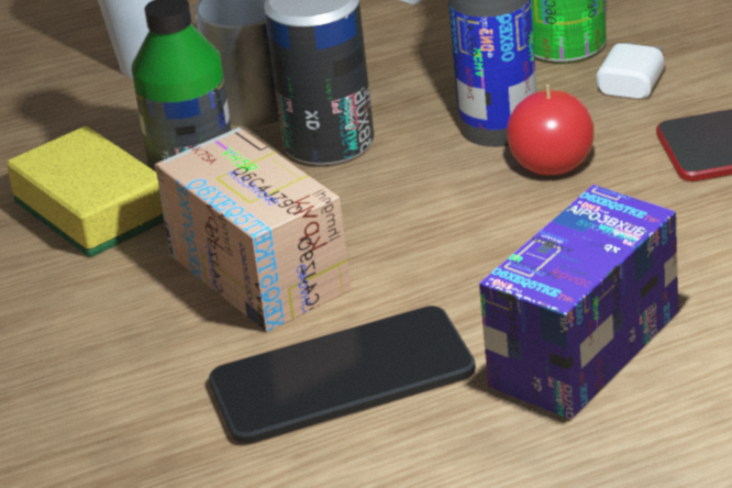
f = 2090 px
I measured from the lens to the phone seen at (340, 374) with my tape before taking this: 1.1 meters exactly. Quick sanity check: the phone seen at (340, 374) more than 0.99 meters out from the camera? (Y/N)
Y
